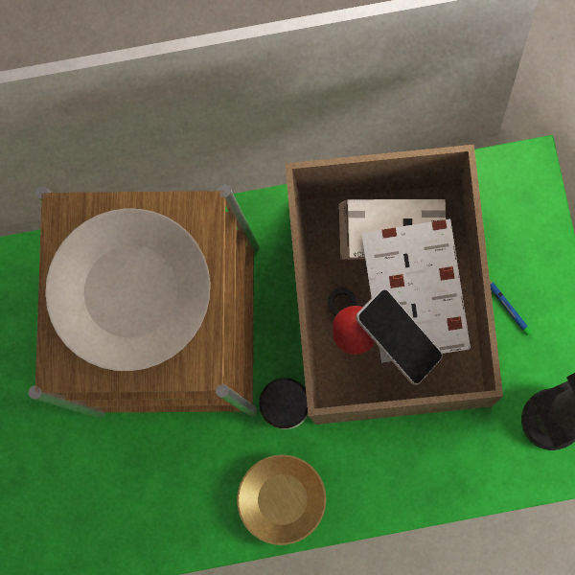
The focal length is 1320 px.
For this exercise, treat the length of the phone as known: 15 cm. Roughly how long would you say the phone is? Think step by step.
Physical span ≈ 15.0 cm (as stated)
So the length is 15.0 cm.
